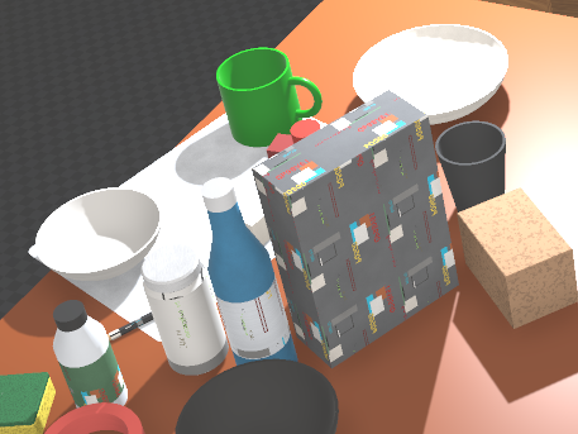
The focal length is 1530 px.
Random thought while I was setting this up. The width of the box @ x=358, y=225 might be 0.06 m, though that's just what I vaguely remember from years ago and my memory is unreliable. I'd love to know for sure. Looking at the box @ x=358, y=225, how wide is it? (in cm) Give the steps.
Distance from the camera ≈ 149.6 cm
Endpoints: (275, 252), (444, 206)
Span in the image = √((444 - 275)² + (252 - 206)²) = 175 px
Physical span = distance from the camera · span in the image / focal length = 149.6 · 175 / 1530 = 17.1 cm
